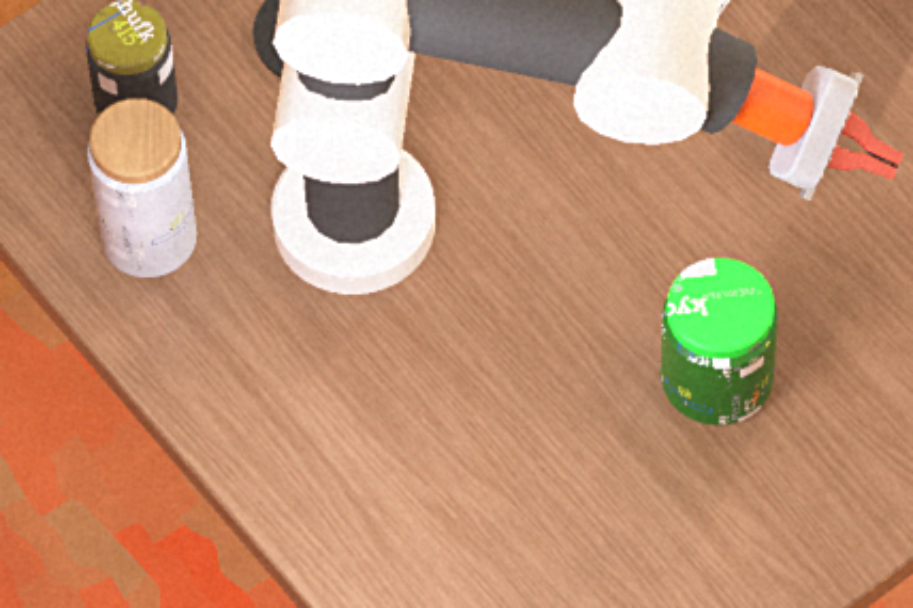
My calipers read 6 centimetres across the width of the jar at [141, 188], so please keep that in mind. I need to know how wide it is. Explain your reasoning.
True span = 6.0 cm (your figure)
There's nothing to calculate: the width is 6.0 cm.
